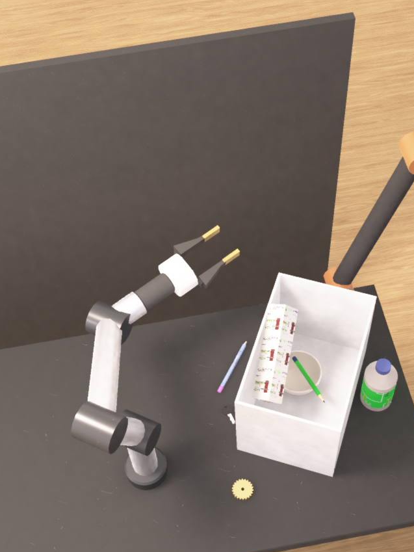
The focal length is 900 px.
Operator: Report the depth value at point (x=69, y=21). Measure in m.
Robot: 3.69 meters
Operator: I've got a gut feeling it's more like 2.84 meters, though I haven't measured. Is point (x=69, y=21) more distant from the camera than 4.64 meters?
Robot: Nope
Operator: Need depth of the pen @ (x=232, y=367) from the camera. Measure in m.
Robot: 1.95 meters
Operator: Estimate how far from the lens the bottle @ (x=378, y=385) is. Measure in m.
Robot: 1.8 meters
